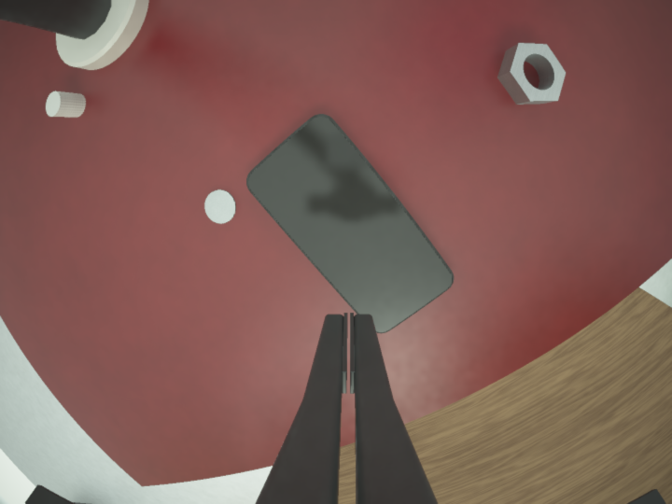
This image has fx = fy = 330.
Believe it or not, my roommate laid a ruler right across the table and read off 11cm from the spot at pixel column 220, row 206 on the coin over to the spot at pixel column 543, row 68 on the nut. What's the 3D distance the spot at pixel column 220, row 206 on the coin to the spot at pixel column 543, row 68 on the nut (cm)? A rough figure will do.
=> 11cm
